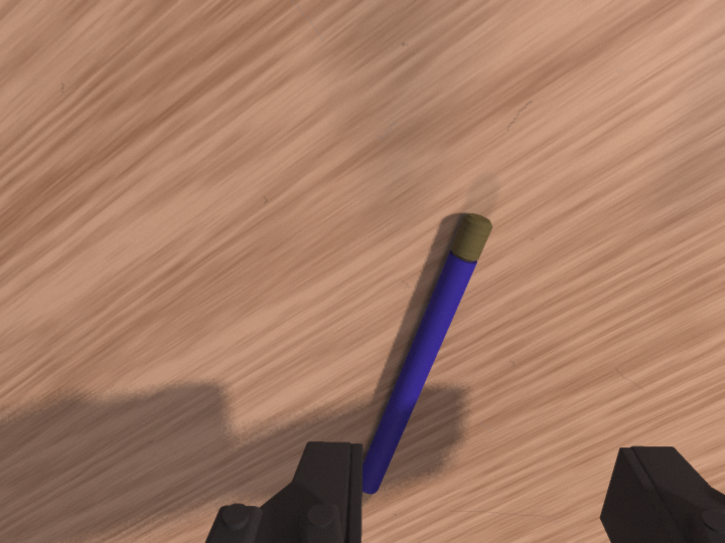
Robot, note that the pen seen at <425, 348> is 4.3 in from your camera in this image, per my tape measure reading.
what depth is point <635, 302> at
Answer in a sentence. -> That's 4.4 in.
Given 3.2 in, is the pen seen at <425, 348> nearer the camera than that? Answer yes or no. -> no
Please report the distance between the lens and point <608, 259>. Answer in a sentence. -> The camera is 4.2 in from point <608, 259>.
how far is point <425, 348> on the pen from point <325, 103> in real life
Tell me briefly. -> Straight line: 2 in.
